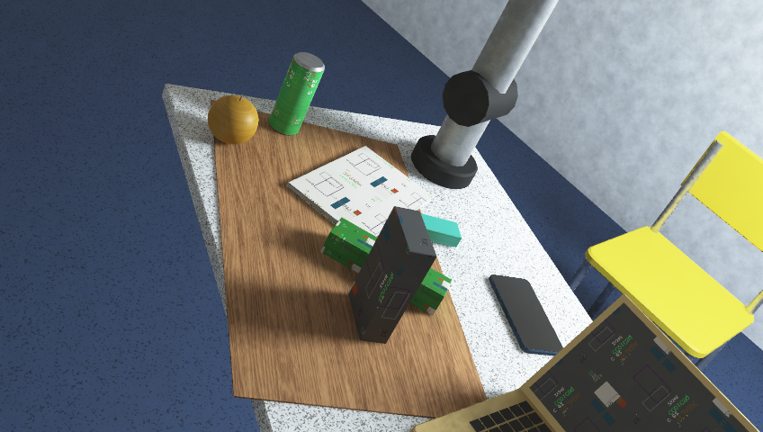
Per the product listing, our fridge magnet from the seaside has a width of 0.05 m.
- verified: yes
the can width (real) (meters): 0.05
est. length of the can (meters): 0.14
